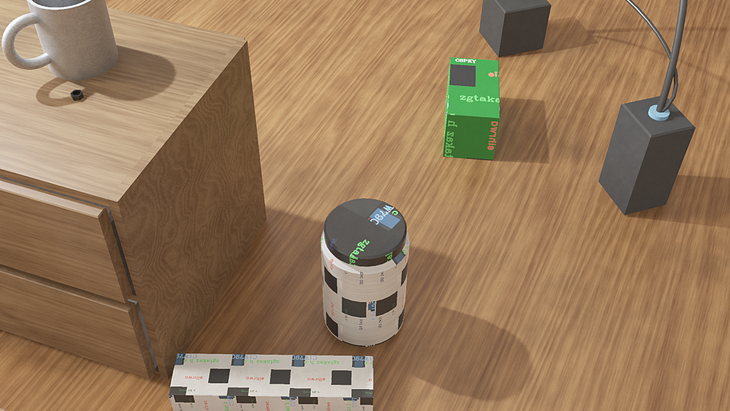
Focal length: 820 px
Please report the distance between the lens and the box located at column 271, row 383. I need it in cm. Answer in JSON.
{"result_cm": 79.9}
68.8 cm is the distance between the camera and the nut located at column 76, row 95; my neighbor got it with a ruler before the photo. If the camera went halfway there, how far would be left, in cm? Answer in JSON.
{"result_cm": 34.4}
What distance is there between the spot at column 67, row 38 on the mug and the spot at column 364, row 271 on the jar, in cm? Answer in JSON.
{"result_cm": 31.8}
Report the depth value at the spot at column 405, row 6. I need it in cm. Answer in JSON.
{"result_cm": 123.9}
